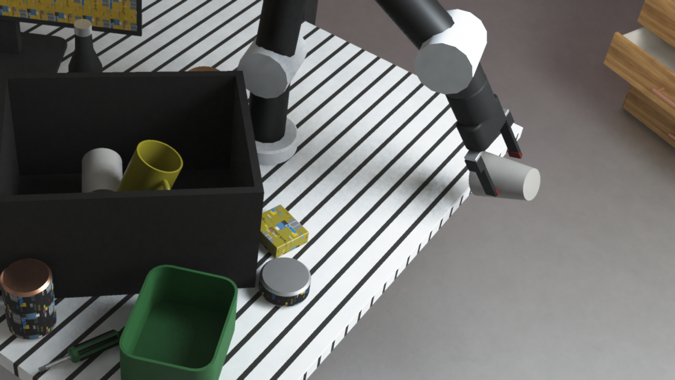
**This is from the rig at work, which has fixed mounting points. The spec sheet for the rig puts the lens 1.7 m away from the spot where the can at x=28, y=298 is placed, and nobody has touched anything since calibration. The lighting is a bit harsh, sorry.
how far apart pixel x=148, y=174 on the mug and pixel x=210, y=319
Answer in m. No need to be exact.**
0.3 m.

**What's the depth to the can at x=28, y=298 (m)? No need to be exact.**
1.7 m.

